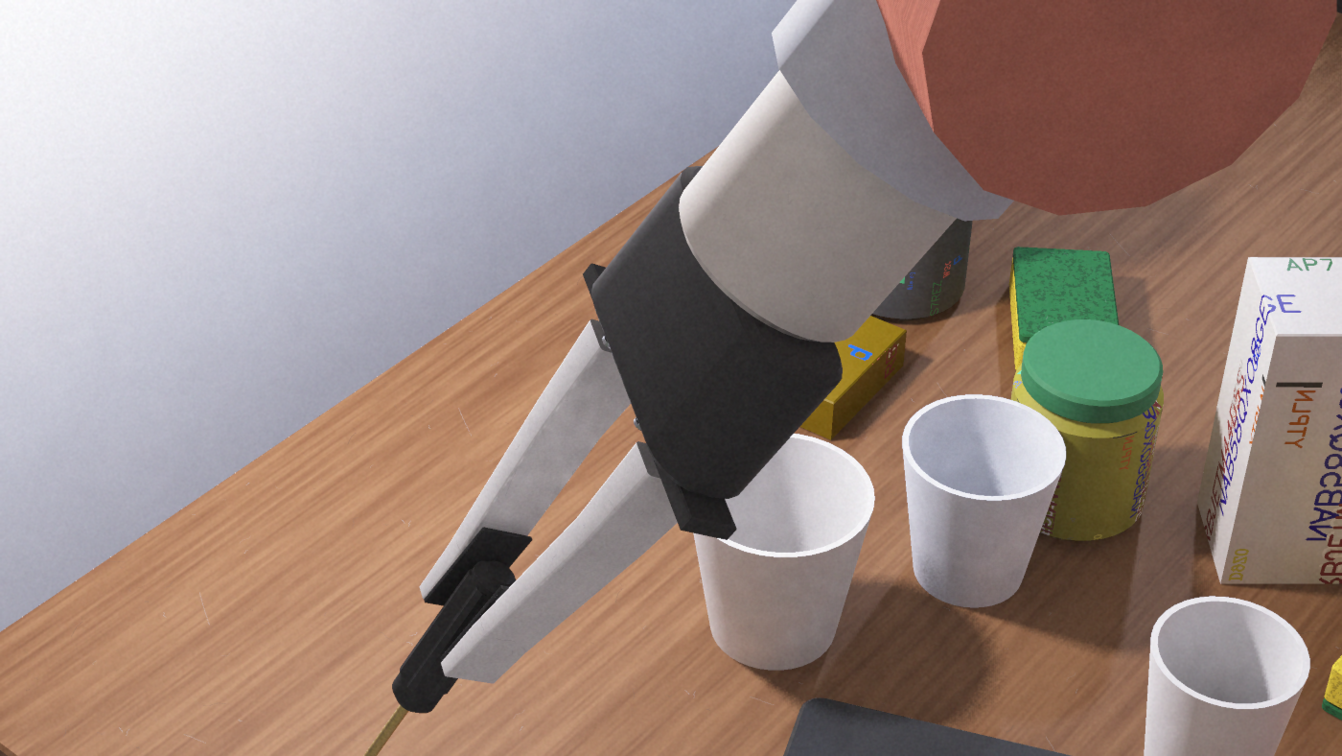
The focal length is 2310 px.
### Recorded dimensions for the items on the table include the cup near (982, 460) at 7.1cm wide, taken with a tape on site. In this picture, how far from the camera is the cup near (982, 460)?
117.3cm

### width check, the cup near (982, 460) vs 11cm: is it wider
No

